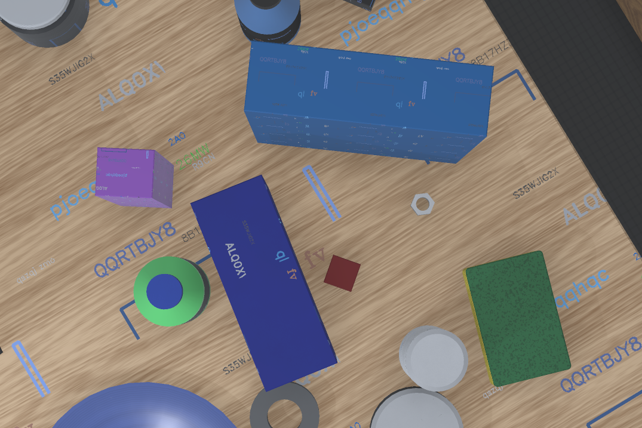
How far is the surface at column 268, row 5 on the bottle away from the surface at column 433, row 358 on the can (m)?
0.33
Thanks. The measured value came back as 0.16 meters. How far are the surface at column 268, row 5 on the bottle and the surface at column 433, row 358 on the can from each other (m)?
0.16
